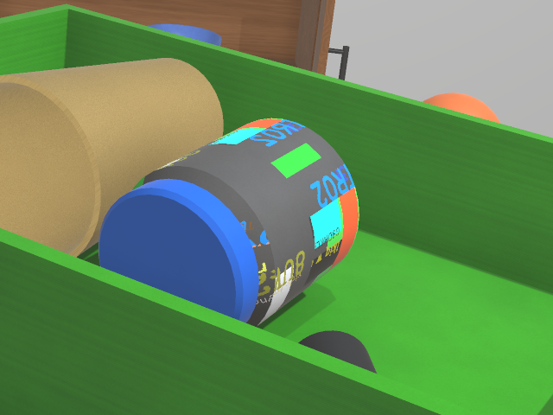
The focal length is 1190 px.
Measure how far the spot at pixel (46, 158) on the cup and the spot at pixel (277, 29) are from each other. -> 195.9 centimetres
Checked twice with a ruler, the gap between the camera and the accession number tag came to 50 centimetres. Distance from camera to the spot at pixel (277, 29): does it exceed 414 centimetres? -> No
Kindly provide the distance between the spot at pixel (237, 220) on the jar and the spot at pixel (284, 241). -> 2.4 centimetres
